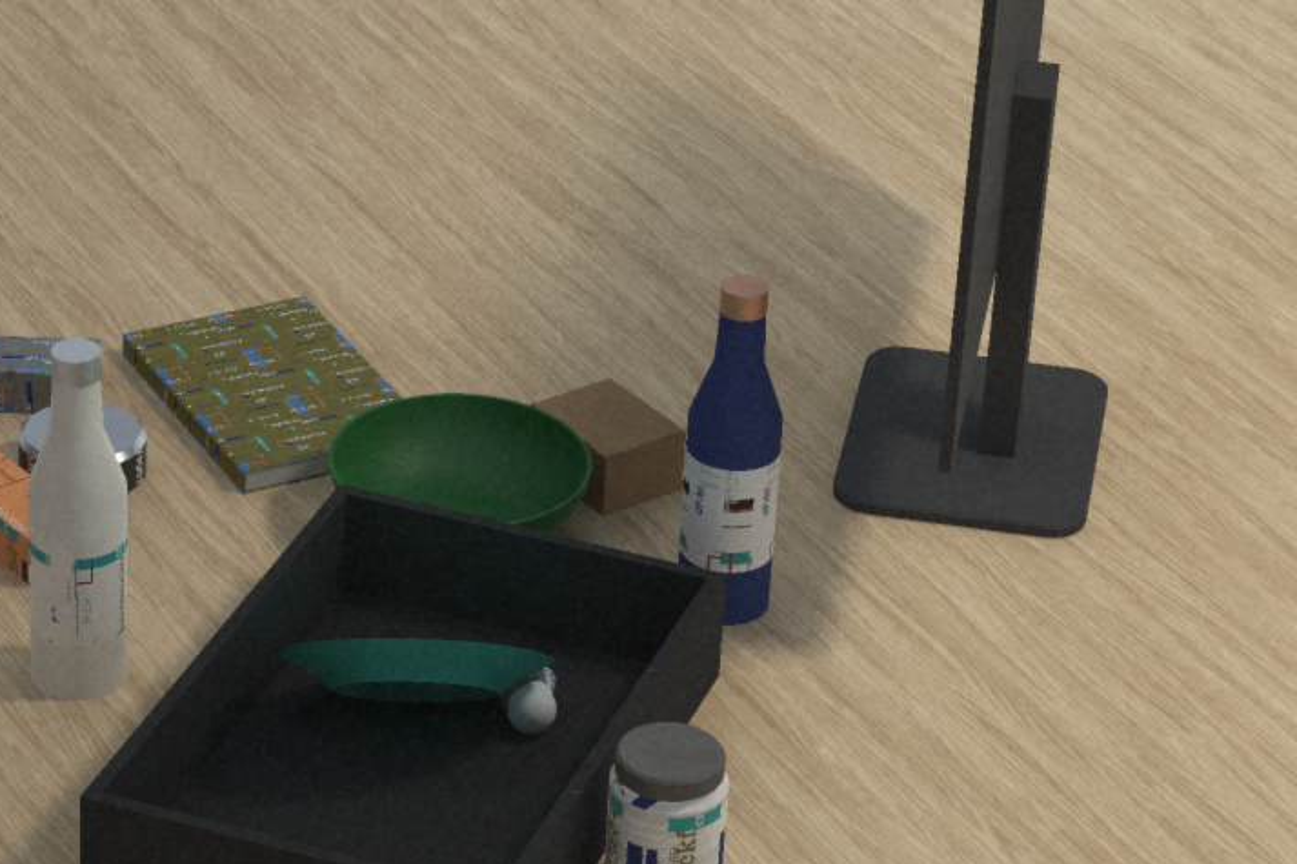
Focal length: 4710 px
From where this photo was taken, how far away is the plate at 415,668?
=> Roughly 9.2 ft from the viewpoint.
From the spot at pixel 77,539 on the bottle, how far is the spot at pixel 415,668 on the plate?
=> approx 0.7 ft
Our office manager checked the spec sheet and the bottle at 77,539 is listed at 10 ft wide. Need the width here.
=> It looks closer to 0.2 ft, so I'd double-check that 10 ft.
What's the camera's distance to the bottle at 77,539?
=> 9.3 ft, roughly.
